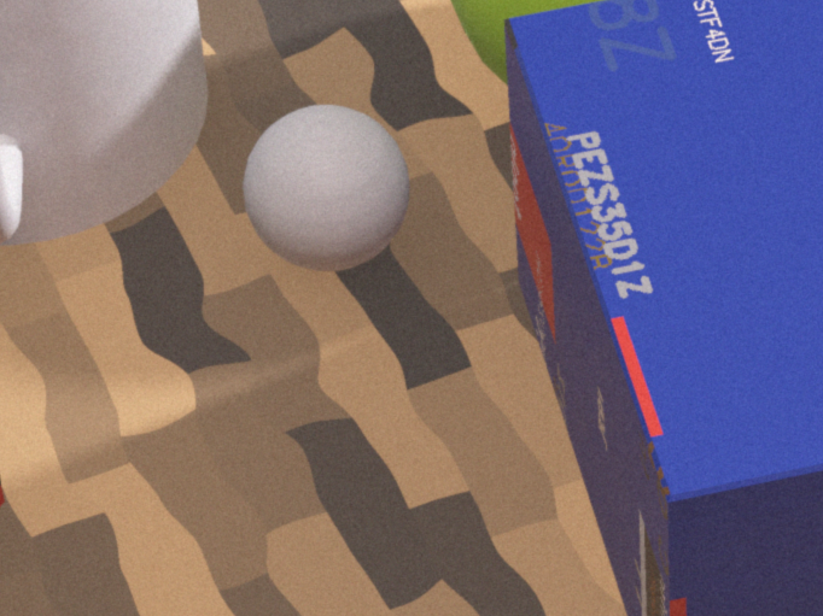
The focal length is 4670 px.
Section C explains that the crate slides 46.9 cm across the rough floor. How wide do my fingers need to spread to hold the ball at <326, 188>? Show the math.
Distance ≈ 90.8 cm
Opposite edges: (252, 225), (400, 151)
Span in the image = √((400 - 252)² + (225 - 151)²) = 165 px
True span = distance × span in the image / focal length = 90.8 × 165 / 4670 = 3.2 cm
